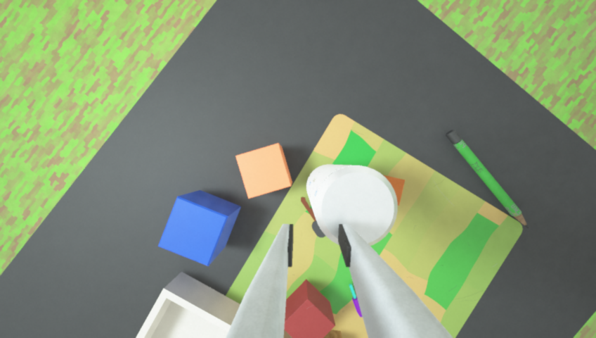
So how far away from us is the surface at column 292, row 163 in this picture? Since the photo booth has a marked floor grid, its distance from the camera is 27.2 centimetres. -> Along the camera's viewing axis, the surface at column 292, row 163 is 27.2 centimetres out.
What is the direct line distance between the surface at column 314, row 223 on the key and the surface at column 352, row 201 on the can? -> Taking depth into account, the surface at column 314, row 223 on the key and the surface at column 352, row 201 on the can are 14 centimetres apart.
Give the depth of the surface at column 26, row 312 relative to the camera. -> The camera is separated from the surface at column 26, row 312 by 27.6 centimetres.
